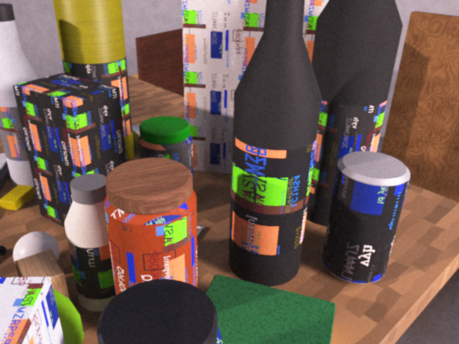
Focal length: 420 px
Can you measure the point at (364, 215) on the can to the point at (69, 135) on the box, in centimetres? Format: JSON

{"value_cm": 29.7}

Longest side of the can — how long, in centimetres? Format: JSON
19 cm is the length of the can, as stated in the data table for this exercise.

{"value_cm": 19}

